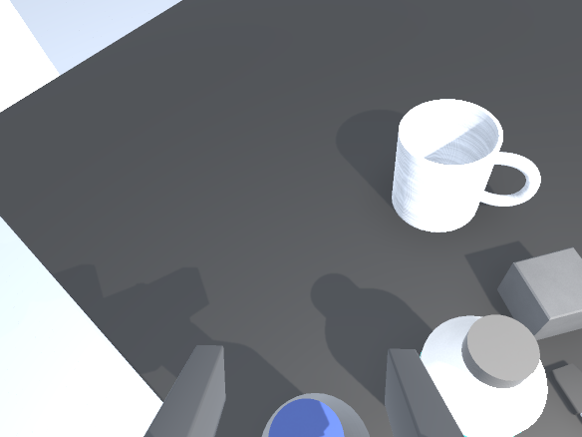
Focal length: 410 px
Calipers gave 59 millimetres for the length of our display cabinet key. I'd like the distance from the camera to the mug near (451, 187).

roughly 321 millimetres

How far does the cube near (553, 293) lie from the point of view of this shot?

roughly 279 millimetres

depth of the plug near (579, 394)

roughly 274 millimetres

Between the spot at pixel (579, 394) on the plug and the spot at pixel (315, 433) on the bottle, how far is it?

roughly 217 millimetres

